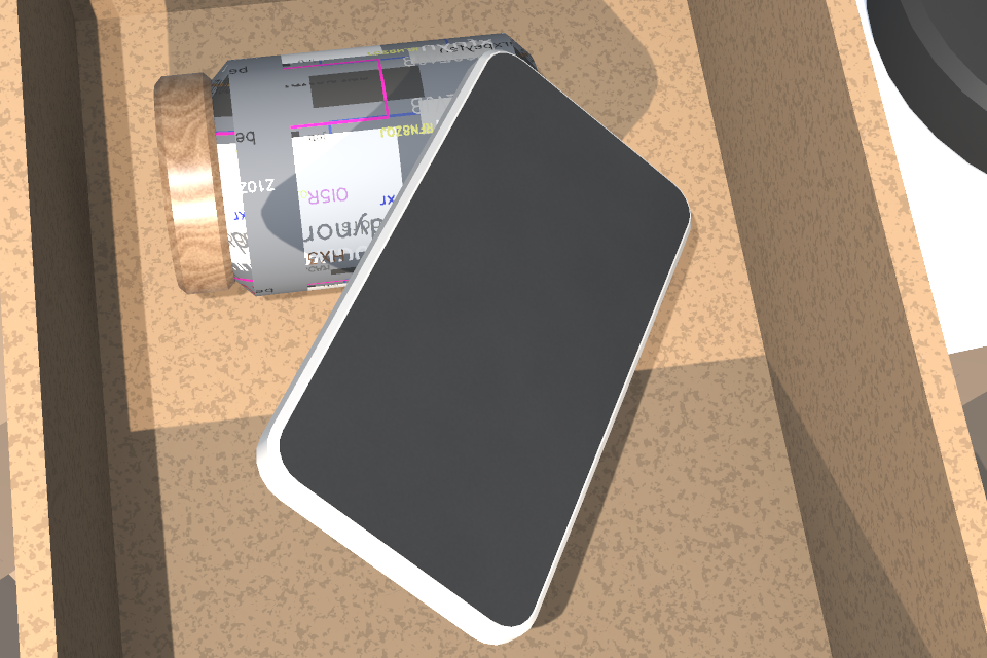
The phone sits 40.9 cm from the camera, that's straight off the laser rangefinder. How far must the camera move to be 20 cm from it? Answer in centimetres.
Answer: 20.9 cm
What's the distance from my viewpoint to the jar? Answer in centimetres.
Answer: 45.7 cm
